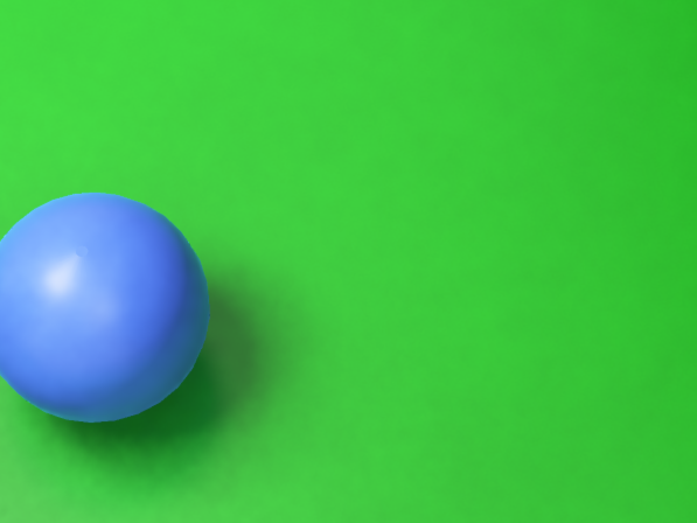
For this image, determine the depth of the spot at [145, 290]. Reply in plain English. 23.6 in or so.
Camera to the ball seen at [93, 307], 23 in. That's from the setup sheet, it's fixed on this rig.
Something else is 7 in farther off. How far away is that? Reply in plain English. It works out to 30 in.
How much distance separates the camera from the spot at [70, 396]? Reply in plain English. That's 23.4 in.
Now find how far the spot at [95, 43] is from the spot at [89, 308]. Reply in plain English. It comes to 4.8 in.
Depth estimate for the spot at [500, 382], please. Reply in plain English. The depth is 24.8 in.
